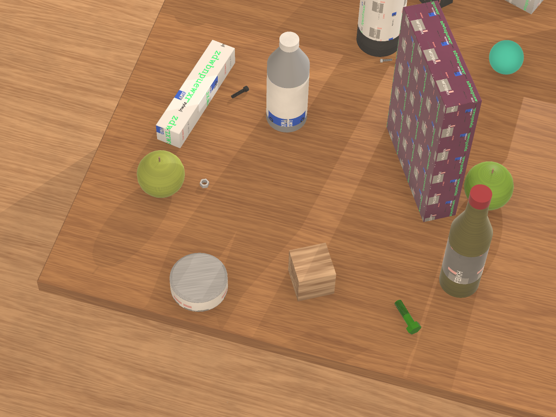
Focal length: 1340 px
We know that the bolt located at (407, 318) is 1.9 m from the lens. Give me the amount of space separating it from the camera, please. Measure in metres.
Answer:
1.9 meters
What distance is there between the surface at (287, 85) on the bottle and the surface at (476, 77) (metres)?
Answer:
~0.35 meters
